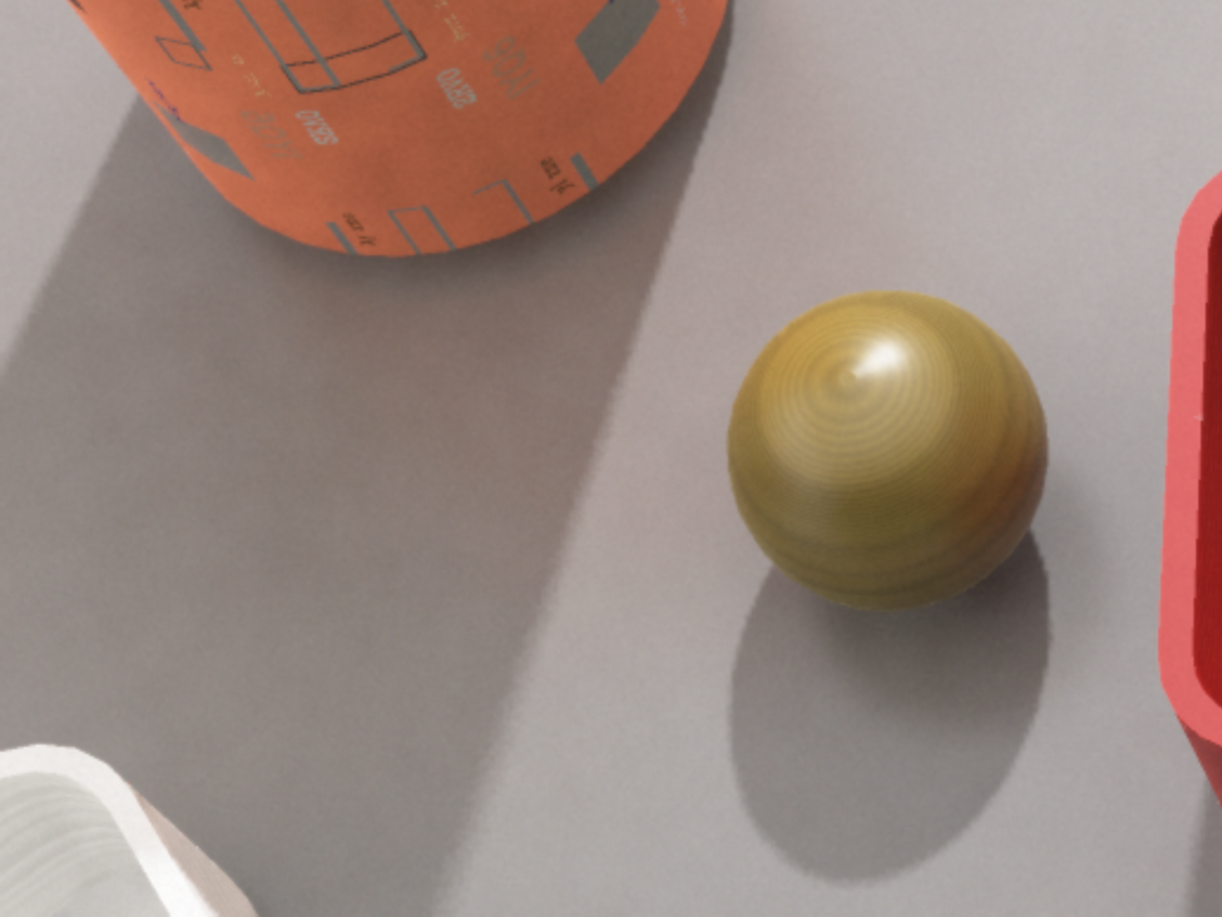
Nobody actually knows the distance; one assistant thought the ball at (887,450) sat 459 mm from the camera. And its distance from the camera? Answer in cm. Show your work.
Physical span ≈ 3.9 cm
Opposite edges: (729, 451), (1048, 451)
Apparent span = 1048 - 729 = 319 px
Focal length ≈ 4280 px
Distance from the camera = focal length · physical span / apparent span = 4280 · 3.9 / 319 = 52.3 cm
